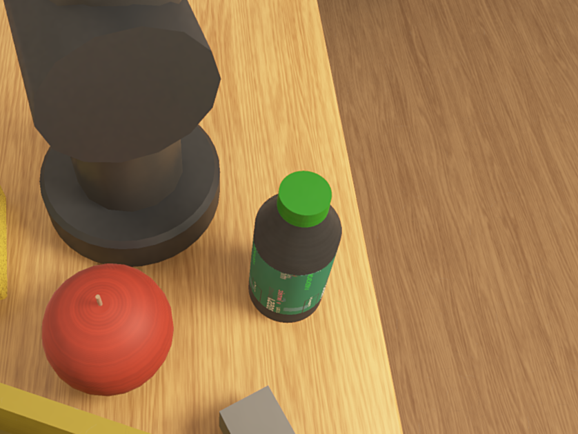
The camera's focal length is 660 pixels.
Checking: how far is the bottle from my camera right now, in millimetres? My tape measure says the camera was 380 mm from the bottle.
380
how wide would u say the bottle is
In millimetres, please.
50
